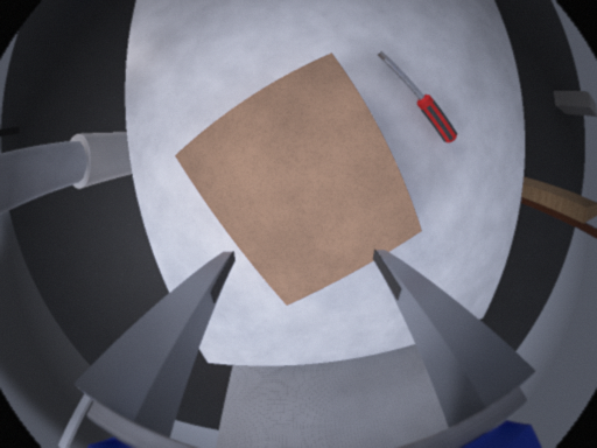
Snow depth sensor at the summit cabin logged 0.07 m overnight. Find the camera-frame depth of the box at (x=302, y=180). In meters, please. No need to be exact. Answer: 0.19 m.
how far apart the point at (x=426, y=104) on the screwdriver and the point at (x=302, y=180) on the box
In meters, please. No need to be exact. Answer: 0.18 m.
